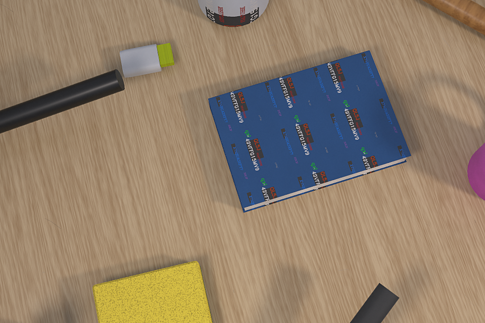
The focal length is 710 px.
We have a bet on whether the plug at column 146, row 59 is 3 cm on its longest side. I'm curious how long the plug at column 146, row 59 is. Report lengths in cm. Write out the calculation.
Distance from the camera ≈ 76.3 cm
Endpoints: (122, 64), (172, 54)
Size in pixels = √((172 − 122)² + (64 − 54)²) = 51 px
Real size = distance from the camera × size in pixels / focal length = 76.3 × 51 / 710 = 5.5 cm
